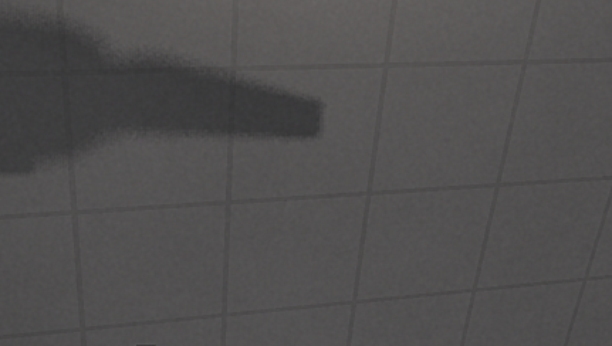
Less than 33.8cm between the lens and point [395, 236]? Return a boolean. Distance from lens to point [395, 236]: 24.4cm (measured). True
